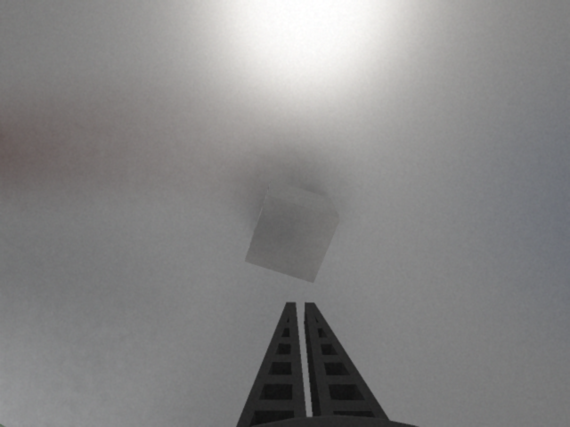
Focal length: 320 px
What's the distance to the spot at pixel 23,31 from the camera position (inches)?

7in

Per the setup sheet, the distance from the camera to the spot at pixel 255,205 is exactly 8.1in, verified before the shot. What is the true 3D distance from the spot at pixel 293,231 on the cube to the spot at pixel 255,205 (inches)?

1.8in

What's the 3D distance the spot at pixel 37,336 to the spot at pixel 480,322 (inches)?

12.7in

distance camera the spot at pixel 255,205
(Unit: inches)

8.1in

